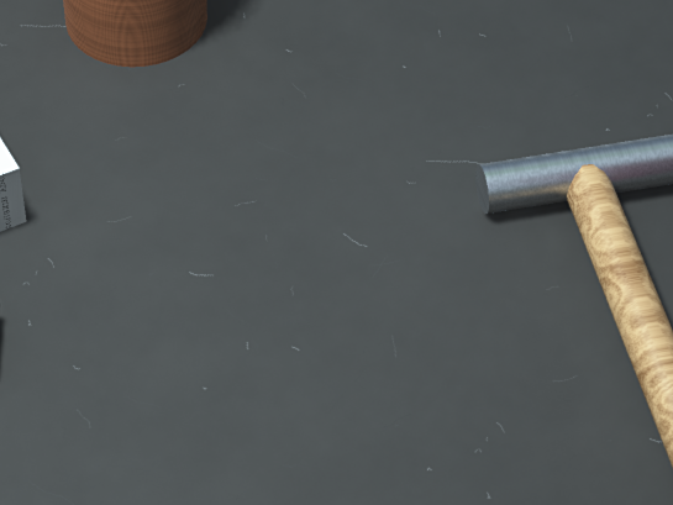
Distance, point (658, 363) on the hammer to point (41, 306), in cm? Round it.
About 31 cm.
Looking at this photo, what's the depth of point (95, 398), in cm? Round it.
About 111 cm.
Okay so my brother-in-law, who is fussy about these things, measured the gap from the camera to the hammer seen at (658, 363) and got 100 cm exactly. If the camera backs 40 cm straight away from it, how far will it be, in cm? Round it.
140 cm.
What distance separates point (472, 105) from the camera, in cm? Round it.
About 114 cm.
